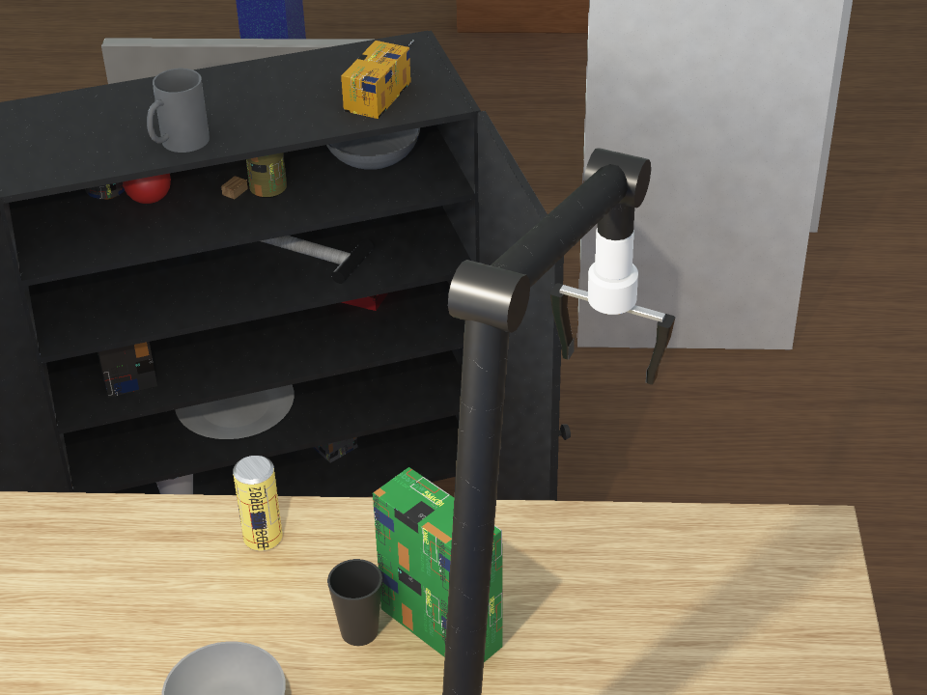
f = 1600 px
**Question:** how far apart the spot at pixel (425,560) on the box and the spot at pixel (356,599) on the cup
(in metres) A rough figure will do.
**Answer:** 0.1 m

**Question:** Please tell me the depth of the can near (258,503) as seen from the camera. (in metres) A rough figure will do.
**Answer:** 2.1 m

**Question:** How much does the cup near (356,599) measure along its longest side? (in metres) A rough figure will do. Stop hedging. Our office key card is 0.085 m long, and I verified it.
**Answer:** 0.1 m

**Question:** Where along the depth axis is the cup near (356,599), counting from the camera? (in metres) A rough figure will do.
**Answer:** 2 m

